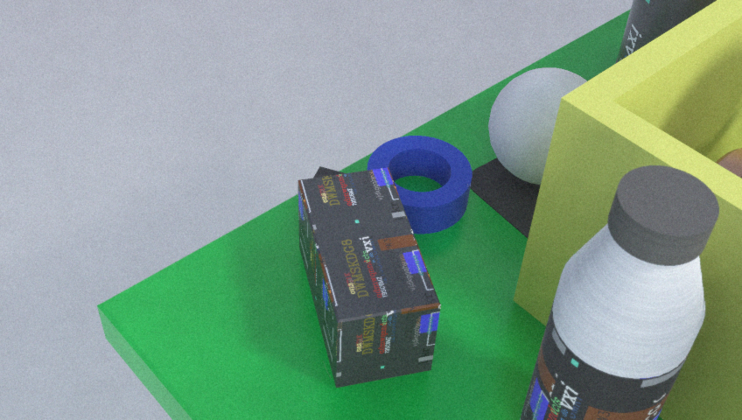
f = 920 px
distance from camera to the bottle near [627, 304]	28.4 centimetres
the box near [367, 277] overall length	9.3 centimetres
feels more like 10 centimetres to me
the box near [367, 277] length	9.3 centimetres
